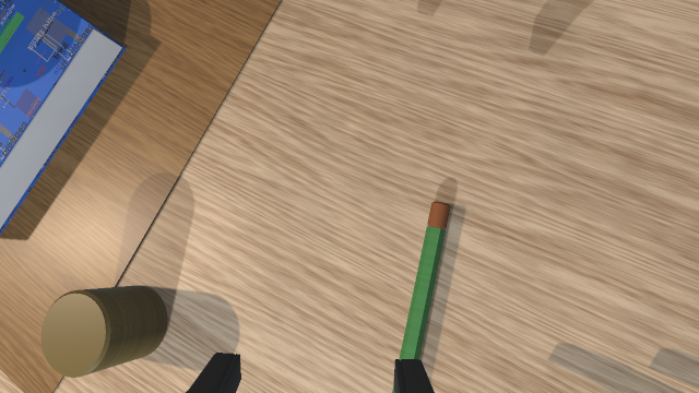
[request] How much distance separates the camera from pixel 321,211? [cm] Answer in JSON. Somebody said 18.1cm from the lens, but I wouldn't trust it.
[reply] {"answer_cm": 23.6}
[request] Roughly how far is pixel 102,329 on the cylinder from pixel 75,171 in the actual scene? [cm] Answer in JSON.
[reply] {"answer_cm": 12.5}
